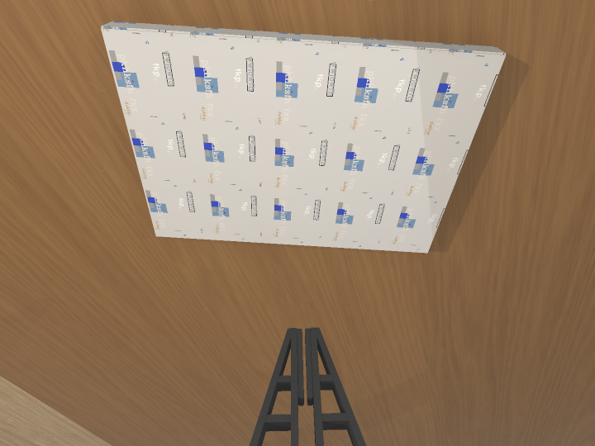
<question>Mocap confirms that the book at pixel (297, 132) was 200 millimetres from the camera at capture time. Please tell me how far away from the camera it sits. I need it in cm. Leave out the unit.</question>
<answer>20</answer>
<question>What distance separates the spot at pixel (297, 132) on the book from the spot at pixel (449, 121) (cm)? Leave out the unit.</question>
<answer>8.3</answer>
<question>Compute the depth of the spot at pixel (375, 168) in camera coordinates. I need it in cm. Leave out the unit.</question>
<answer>21.3</answer>
